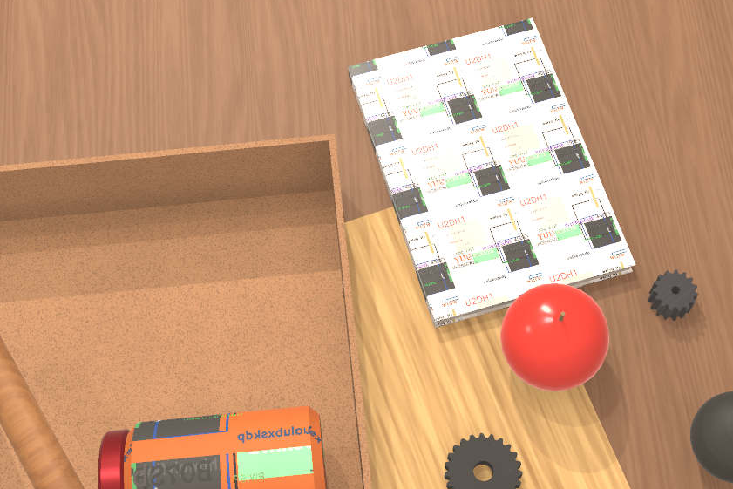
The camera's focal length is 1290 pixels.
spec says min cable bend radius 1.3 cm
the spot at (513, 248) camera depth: 87.3 cm
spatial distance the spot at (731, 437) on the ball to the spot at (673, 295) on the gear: 11.3 cm
